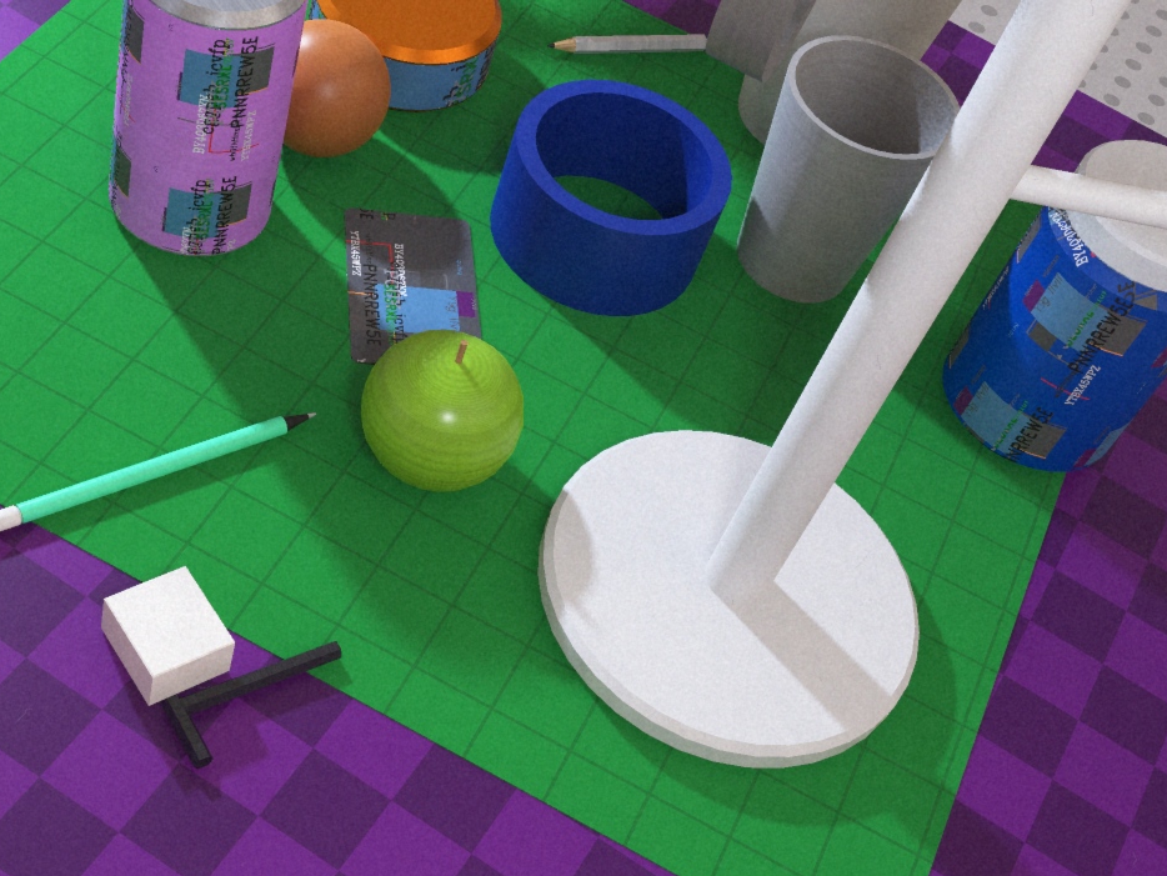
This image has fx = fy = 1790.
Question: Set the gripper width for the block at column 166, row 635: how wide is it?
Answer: 1.4 inches

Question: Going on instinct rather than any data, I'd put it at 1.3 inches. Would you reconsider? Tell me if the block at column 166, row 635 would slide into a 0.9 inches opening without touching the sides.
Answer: No

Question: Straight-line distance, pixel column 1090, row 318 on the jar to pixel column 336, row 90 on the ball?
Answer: 12.1 inches

